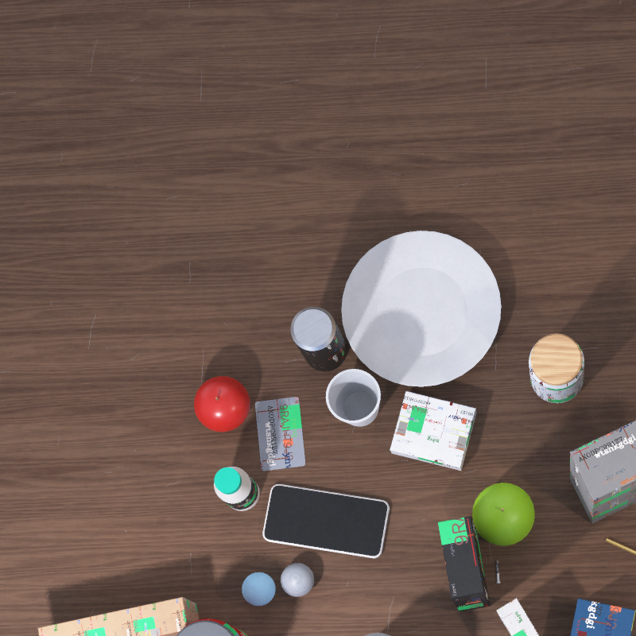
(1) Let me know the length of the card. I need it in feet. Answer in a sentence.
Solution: It measures roughly 0.3 ft.
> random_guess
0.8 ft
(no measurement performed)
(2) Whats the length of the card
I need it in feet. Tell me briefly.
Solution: About 0.3 ft, I think.
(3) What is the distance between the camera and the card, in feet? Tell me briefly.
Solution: 8.4 ft.
